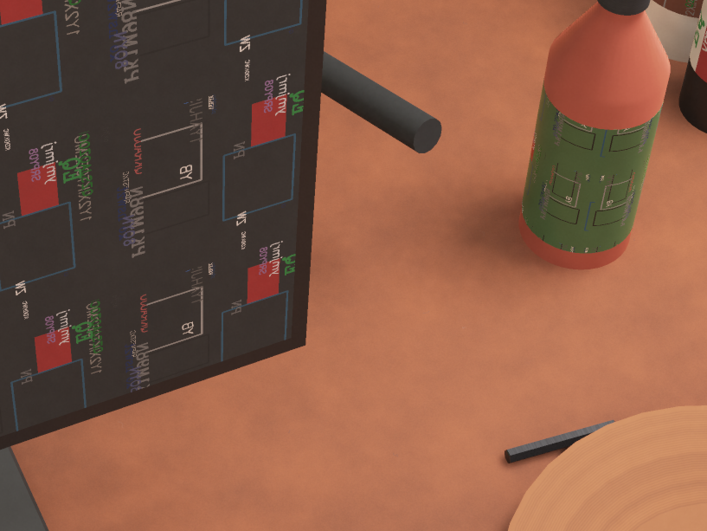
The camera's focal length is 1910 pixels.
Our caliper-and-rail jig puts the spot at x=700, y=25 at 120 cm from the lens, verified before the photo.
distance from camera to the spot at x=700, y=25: 120 cm
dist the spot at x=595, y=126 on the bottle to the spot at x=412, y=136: 10.3 cm
